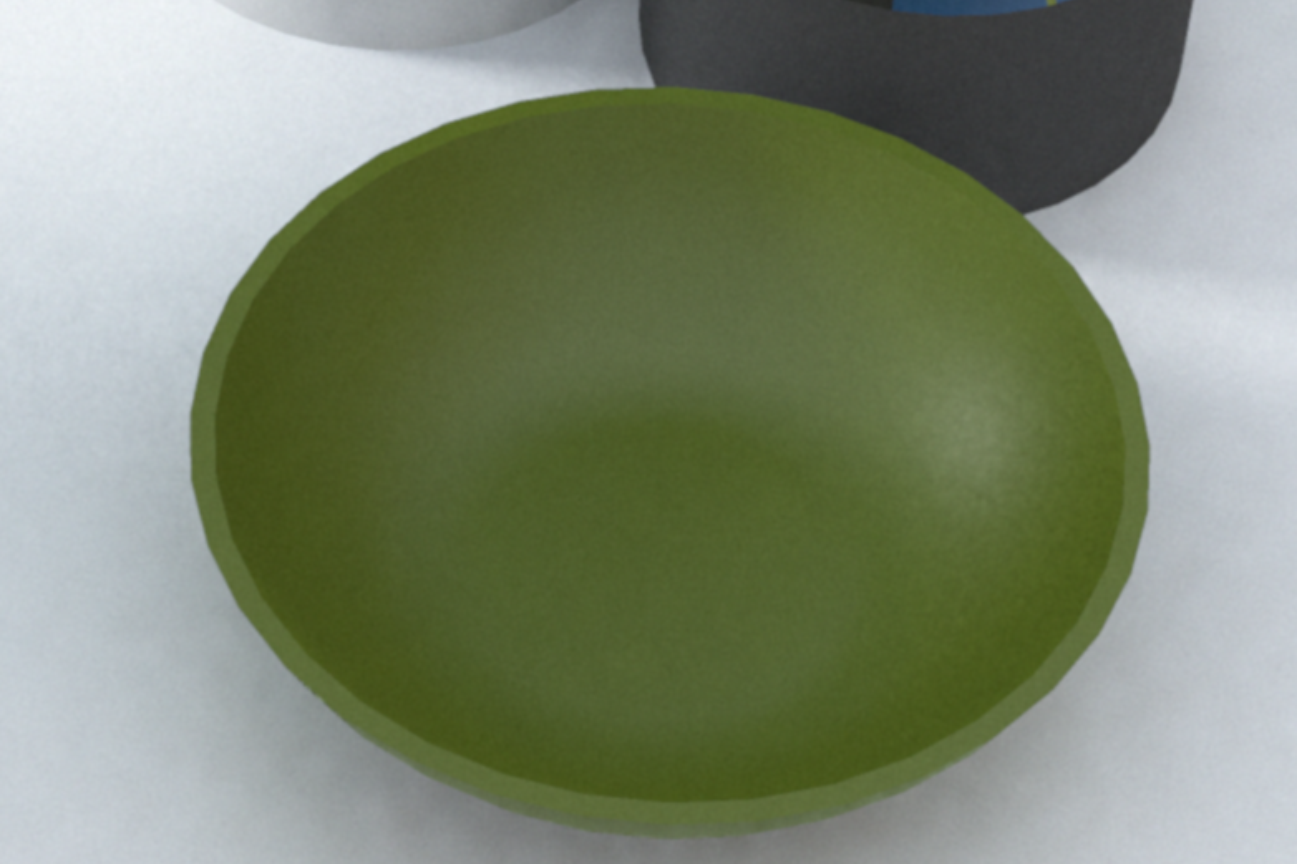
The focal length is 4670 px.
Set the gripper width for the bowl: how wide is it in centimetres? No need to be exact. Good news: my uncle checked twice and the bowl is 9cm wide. 9cm.
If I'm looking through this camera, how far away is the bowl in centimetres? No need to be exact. 46cm.
